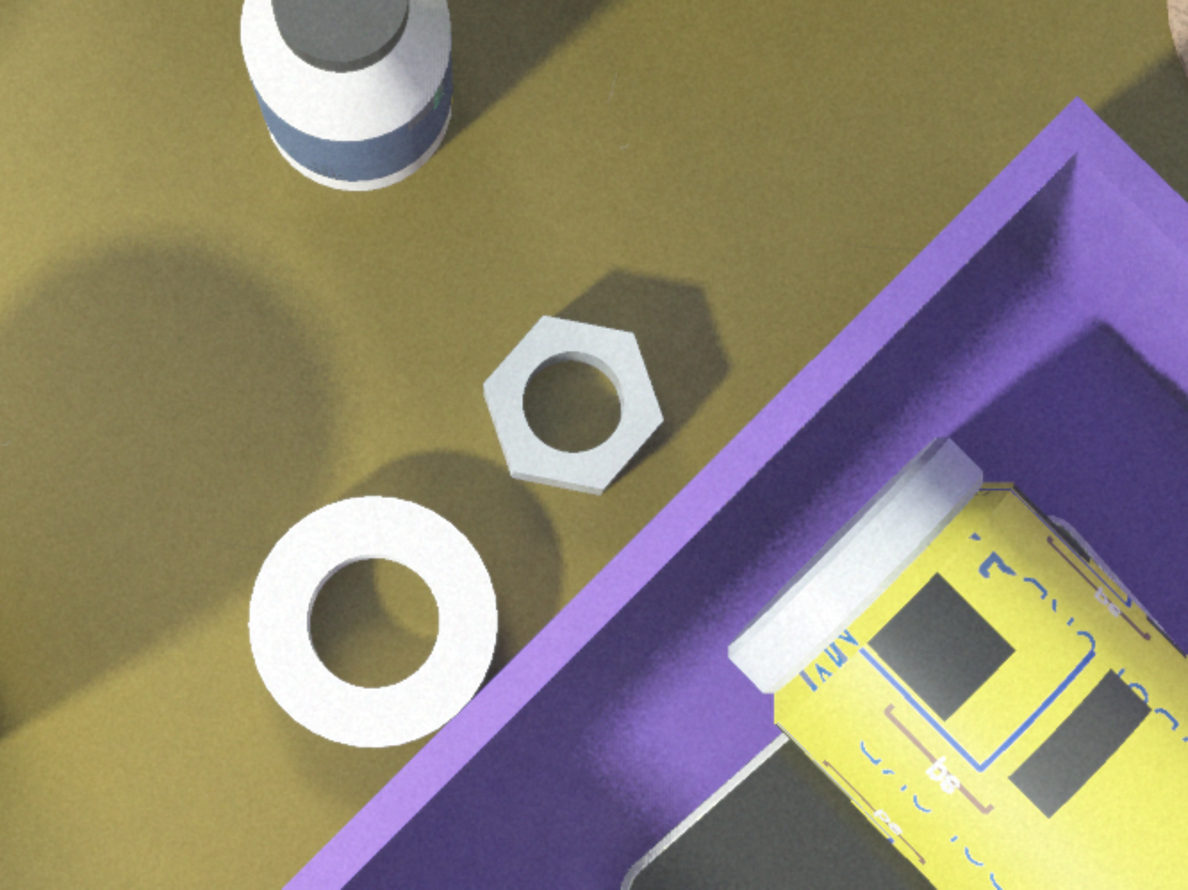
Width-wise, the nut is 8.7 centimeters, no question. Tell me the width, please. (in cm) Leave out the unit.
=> 8.7
